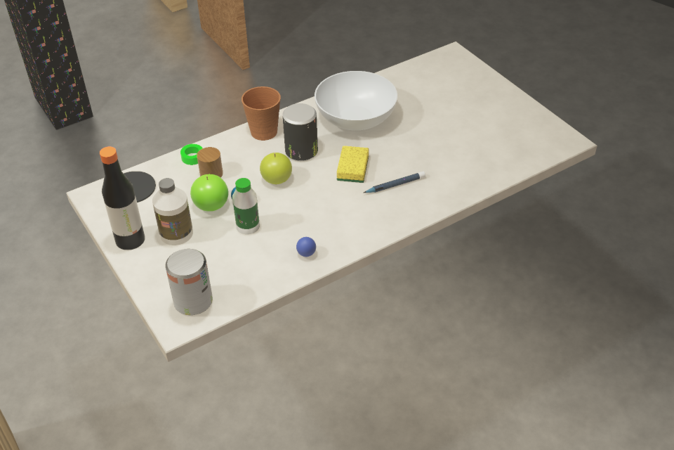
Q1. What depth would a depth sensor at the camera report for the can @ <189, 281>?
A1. 1.56 metres

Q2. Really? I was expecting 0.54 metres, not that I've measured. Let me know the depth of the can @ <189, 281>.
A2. 1.56 metres

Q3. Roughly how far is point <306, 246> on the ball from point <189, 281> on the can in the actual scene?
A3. 0.26 metres

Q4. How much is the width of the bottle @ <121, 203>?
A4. 0.06 metres

